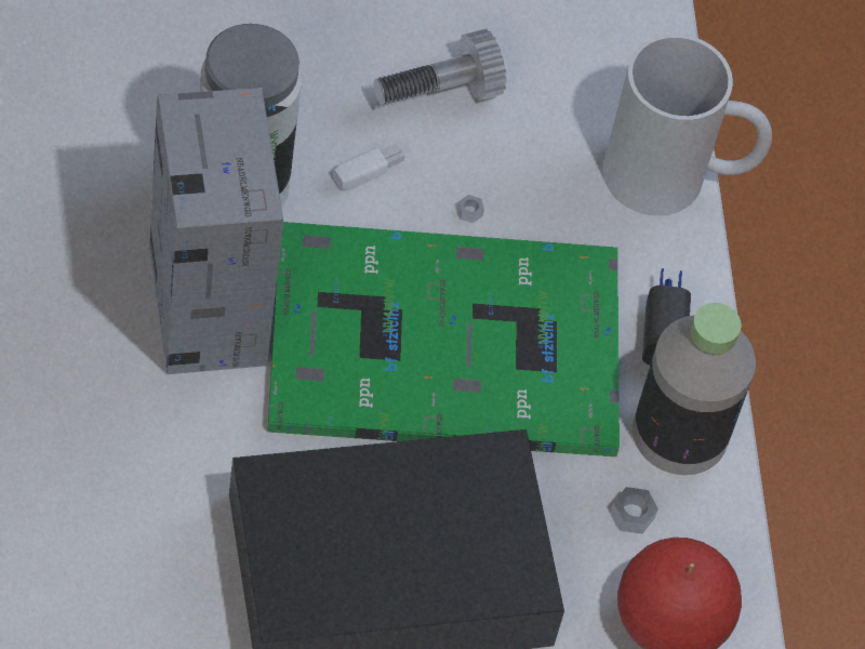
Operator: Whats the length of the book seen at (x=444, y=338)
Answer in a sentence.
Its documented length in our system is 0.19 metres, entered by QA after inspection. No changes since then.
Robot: The true length of the book seen at (x=444, y=338), not its pixel size, is 0.19 metres.
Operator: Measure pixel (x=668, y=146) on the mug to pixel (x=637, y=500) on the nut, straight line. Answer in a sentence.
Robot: From pixel (x=668, y=146) on the mug to pixel (x=637, y=500) on the nut it is 0.2 metres.
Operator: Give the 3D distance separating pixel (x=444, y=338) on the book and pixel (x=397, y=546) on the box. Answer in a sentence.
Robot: The segment joining pixel (x=444, y=338) on the book and pixel (x=397, y=546) on the box has a length of 0.15 metres.
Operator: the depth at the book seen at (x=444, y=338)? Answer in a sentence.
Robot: Measured from the camera, the book seen at (x=444, y=338) is 1.75 metres away.
